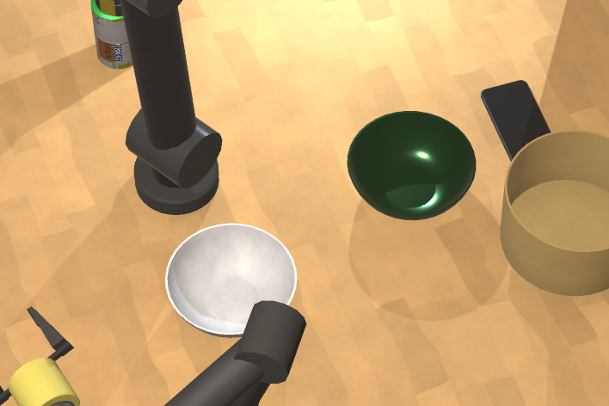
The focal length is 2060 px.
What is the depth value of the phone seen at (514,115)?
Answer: The camera is 2.97 m from the phone seen at (514,115).
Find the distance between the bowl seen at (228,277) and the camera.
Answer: I'd estimate 2.82 m.
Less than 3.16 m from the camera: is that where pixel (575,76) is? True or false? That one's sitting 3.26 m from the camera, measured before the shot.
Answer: false
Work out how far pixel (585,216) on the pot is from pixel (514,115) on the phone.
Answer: 0.21 m
